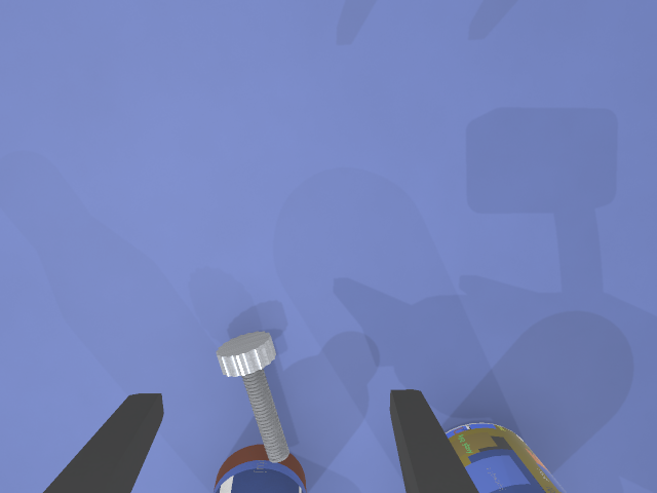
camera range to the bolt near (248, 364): 240 millimetres.
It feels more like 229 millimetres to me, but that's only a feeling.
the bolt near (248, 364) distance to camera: 240 millimetres.
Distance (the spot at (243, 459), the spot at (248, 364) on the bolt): 65 millimetres.
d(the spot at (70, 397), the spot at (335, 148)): 194 millimetres.
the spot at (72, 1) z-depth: 230 millimetres.
